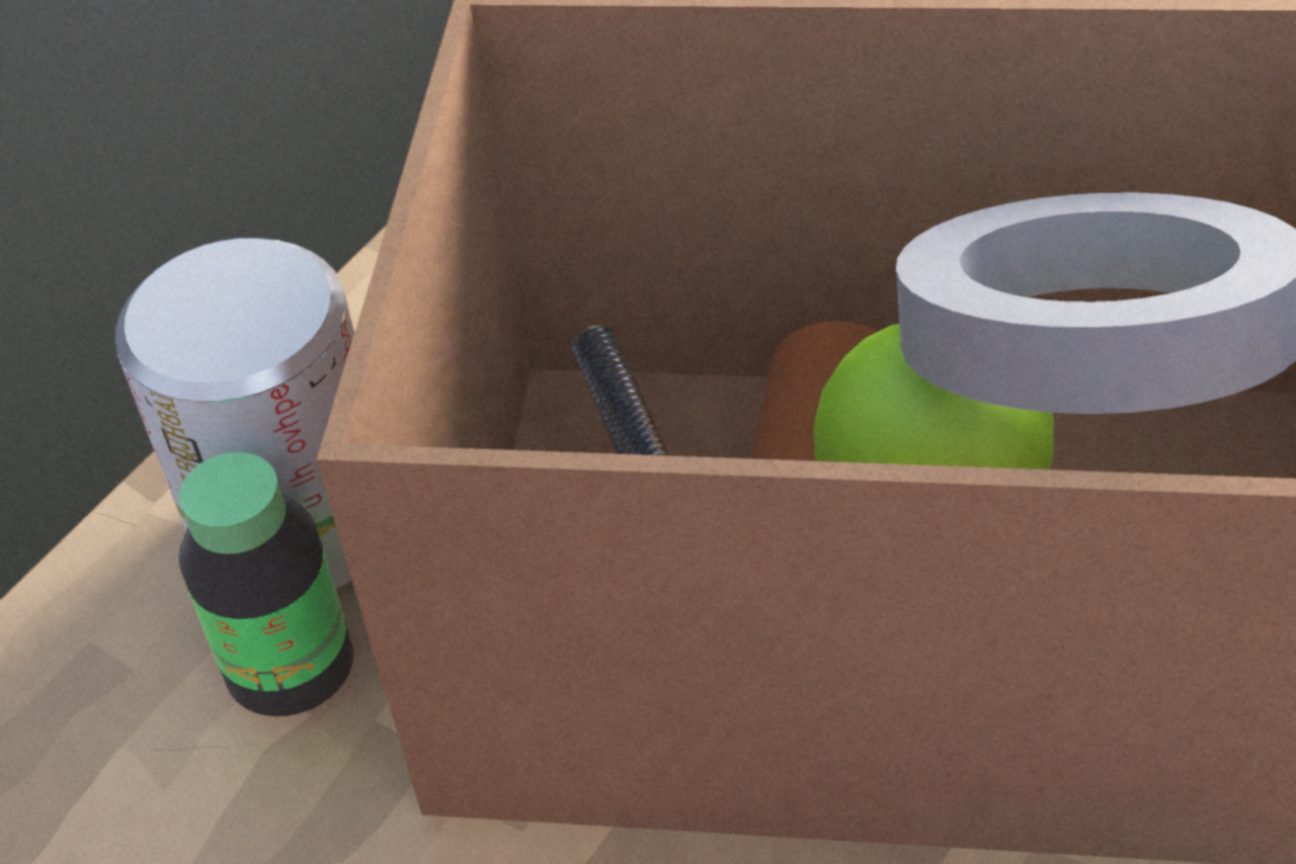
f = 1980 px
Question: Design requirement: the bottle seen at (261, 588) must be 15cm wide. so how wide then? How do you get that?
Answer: Depth ≈ 62.2 cm
Opposite edges: (194, 605), (326, 562)
Apparent size = √((326 - 194)² + (605 - 562)²) = 139 px
Physical size = depth × apparent size / focal length = 62.2 × 139 / 1980 = 4.4 cm
